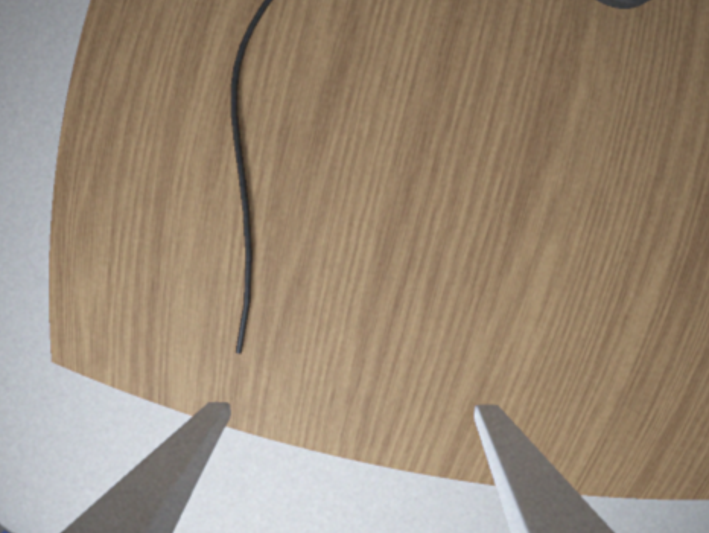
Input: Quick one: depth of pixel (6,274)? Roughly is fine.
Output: 110 cm
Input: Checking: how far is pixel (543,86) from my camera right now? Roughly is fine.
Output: 31 cm
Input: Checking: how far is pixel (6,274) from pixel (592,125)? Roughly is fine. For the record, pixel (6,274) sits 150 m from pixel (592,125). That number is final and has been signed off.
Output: That 150 m doesn't fit this picture. I'd estimate 148 cm.
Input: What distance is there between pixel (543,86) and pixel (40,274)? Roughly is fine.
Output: 131 cm
